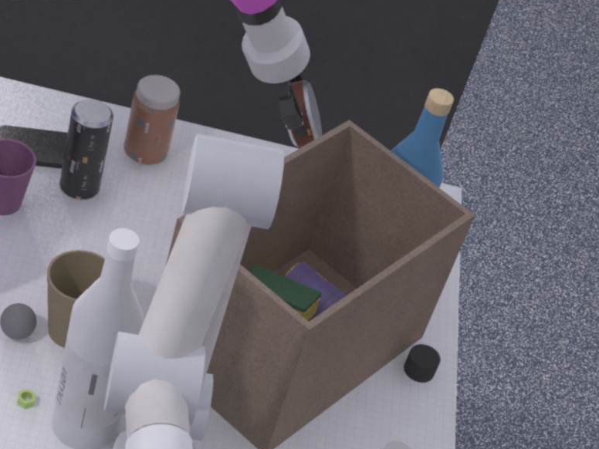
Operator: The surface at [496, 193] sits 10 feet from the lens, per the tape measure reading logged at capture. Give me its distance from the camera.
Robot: 10 feet
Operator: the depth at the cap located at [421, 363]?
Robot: 5.6 feet
